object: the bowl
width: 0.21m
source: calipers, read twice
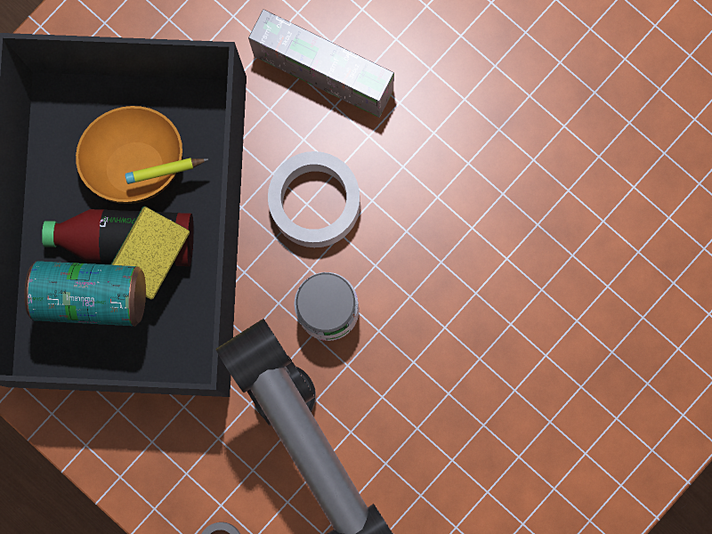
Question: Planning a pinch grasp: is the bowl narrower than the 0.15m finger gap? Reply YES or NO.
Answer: NO

